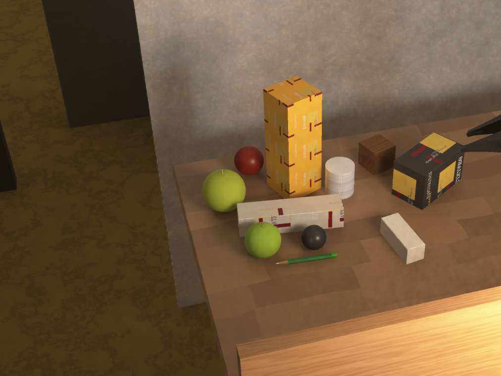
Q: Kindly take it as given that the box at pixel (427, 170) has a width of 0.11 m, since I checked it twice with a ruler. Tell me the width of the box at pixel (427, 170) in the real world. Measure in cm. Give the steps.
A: Actual size = 11.0 cm (given)
Answer: 11.0 cm
